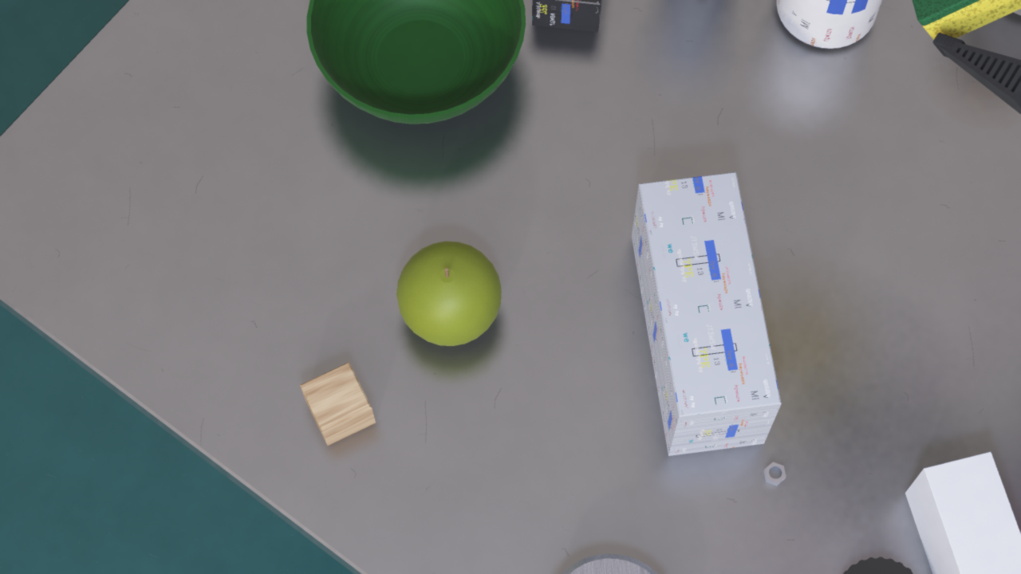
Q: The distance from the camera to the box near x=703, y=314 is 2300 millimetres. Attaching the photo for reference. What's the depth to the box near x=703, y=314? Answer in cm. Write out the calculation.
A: Distance from the camera = 230.0 cm (your figure)
No estimate is needed, so the answer is 230.0 cm.
